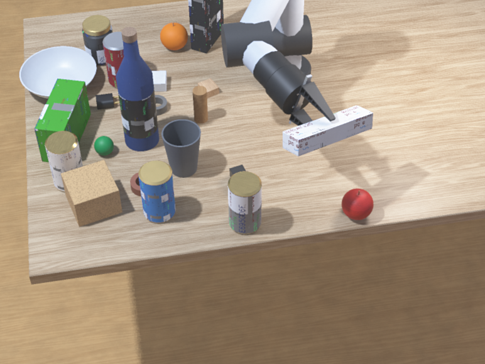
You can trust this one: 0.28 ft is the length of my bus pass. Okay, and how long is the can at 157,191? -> About 0.4 ft.
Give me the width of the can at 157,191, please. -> About 0.2 ft.
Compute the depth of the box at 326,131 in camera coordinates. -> About 5.6 ft.
